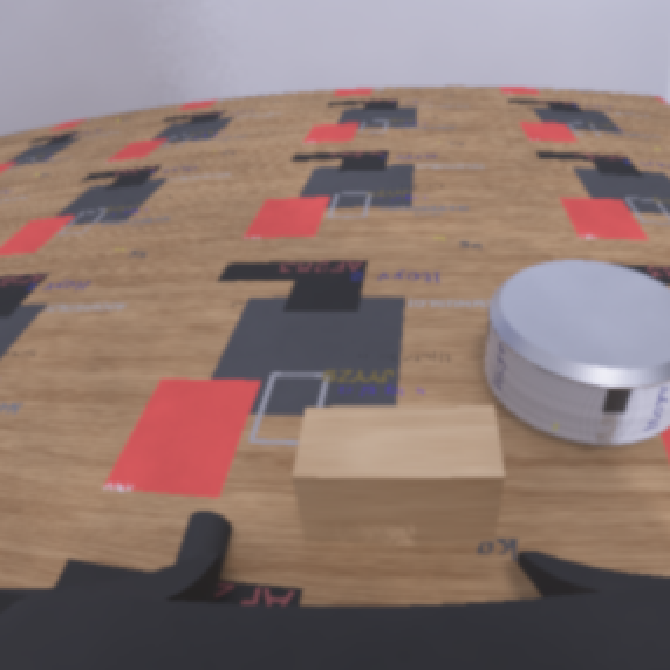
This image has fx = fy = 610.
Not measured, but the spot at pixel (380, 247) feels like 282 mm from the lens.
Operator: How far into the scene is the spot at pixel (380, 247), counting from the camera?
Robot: 350 mm
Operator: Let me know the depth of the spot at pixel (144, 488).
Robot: 208 mm
